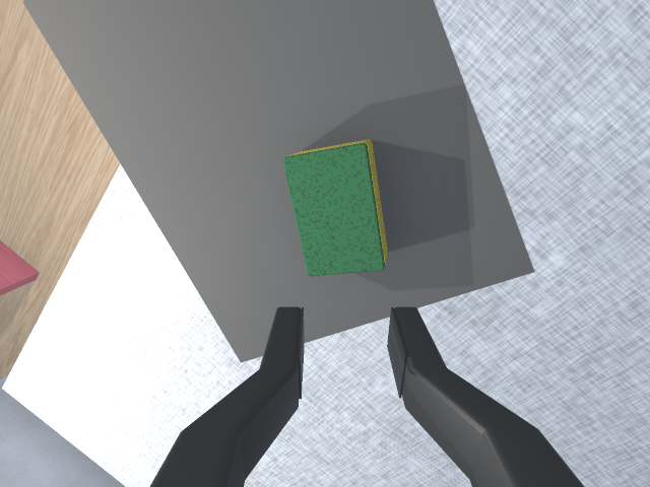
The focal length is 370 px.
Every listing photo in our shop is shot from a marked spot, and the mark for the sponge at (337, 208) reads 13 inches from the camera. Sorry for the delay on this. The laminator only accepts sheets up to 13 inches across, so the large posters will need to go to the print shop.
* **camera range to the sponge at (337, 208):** 13 inches
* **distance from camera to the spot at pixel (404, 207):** 14.3 inches
